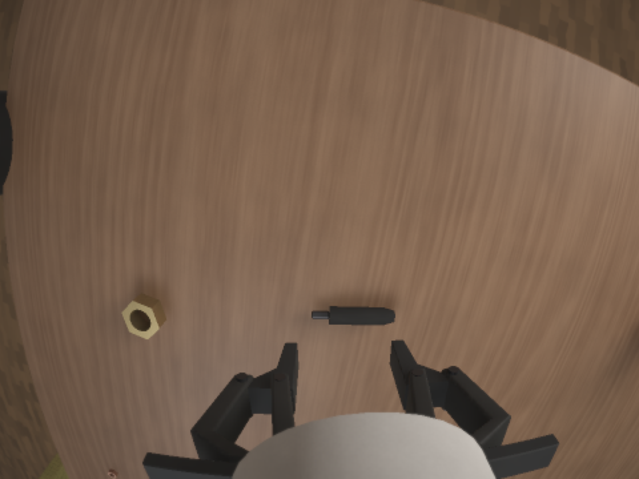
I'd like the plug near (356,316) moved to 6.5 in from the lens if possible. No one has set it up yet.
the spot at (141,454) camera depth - 11.1 in
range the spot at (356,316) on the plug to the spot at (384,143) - 4.1 in
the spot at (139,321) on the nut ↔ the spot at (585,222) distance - 12.6 in
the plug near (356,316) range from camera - 8.8 in
